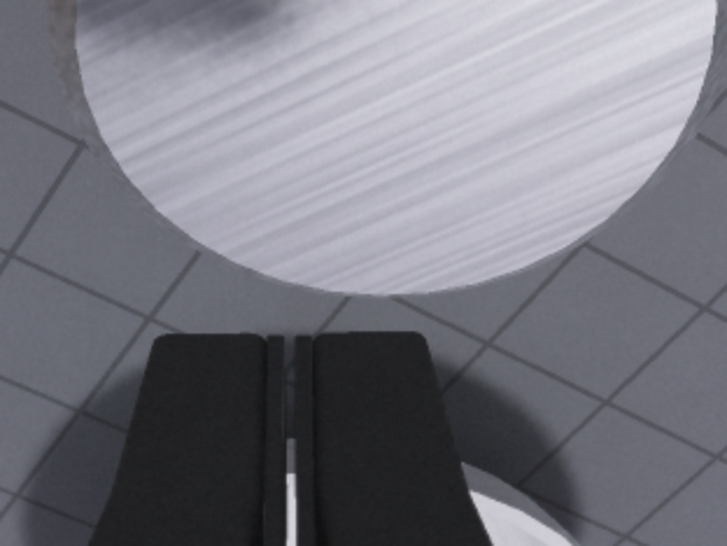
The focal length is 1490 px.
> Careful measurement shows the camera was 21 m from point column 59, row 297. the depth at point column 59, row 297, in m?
That 21 m doesn't fit this picture. I'd estimate 0.248 m.
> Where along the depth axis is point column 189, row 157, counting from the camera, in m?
0.188 m
